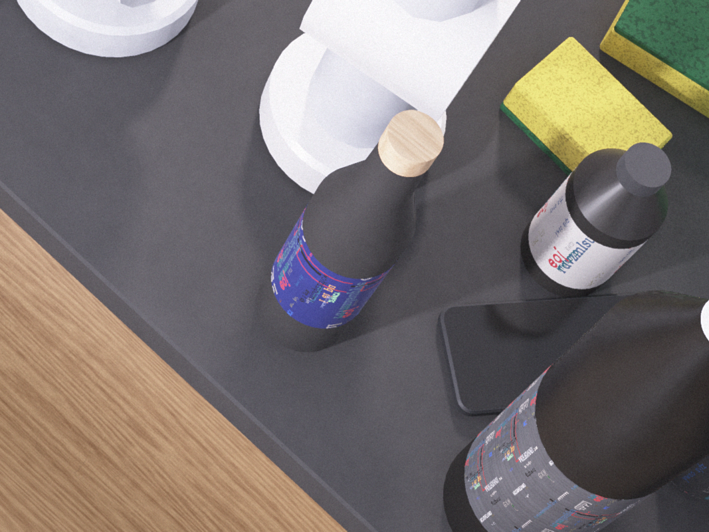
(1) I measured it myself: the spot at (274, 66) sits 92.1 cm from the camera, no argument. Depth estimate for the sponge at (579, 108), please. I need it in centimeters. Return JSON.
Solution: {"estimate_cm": 93.2}
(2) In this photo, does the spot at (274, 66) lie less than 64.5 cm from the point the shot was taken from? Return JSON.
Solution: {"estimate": false}
